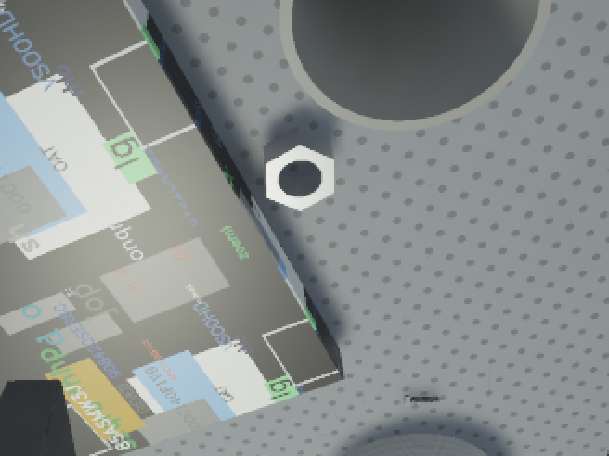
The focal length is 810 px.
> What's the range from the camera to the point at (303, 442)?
~41.8 cm
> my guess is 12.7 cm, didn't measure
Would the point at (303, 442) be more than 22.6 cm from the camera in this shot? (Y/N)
Y
